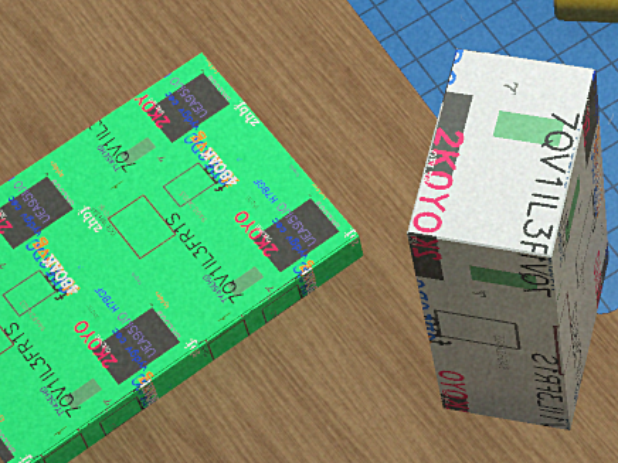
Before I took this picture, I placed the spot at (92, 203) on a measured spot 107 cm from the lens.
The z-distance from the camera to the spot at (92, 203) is 107 cm.
